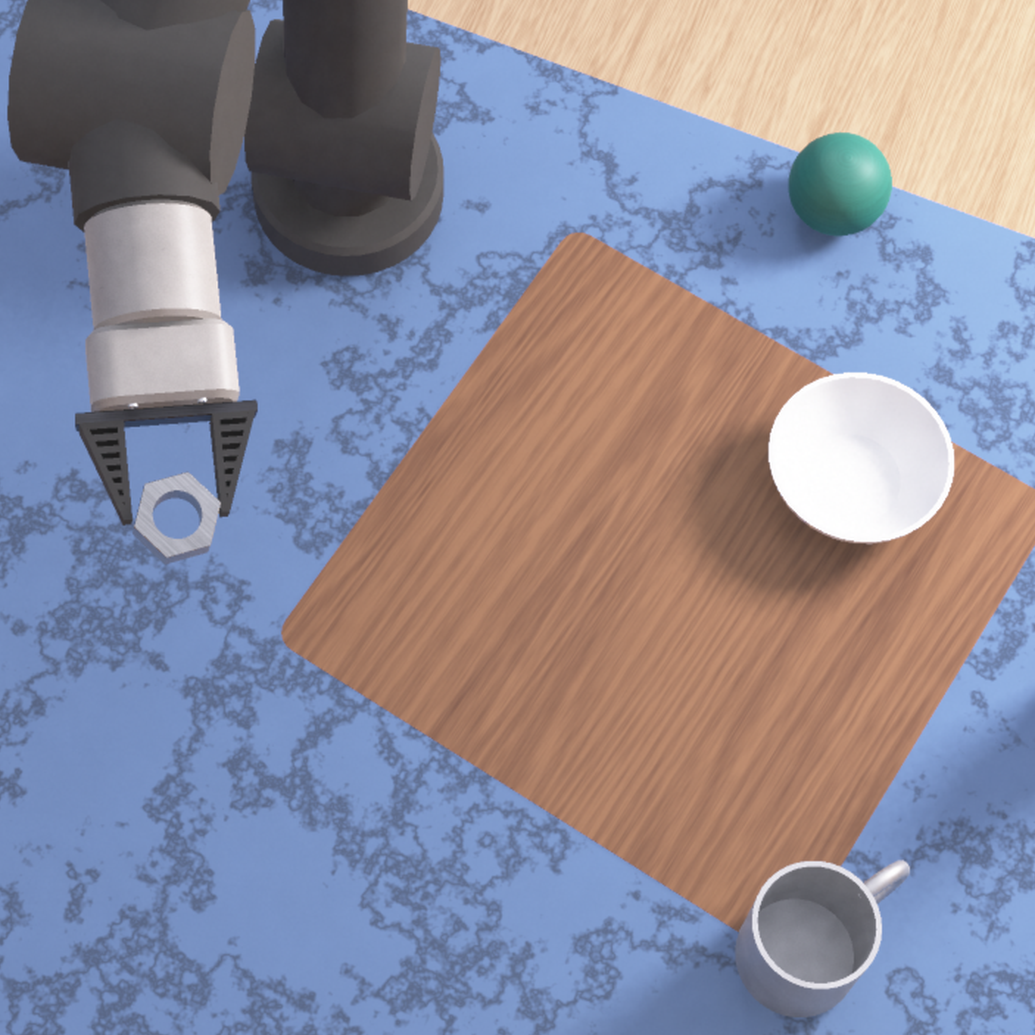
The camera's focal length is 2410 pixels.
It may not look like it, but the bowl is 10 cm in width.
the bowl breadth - 10 cm
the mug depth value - 125 cm
